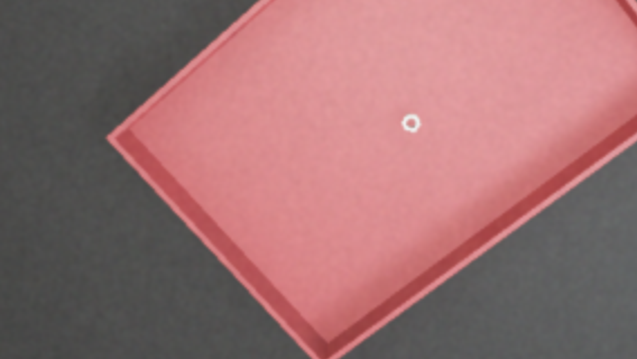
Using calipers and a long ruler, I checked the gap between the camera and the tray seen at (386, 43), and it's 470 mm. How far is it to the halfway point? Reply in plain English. Going by the figure you gave, it's 235 mm.
